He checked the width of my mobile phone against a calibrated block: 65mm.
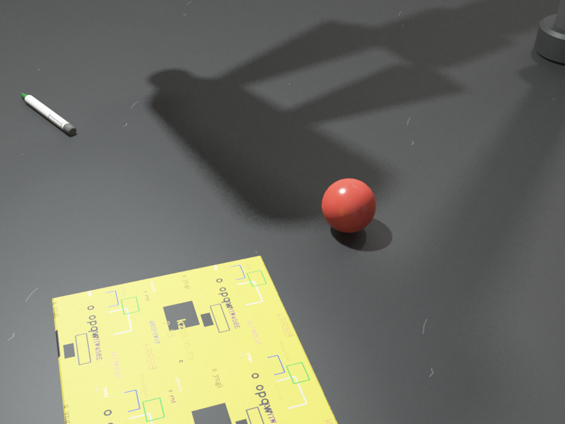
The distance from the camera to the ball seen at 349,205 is 543mm.
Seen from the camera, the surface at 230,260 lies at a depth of 544mm.
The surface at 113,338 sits 348mm from the camera.
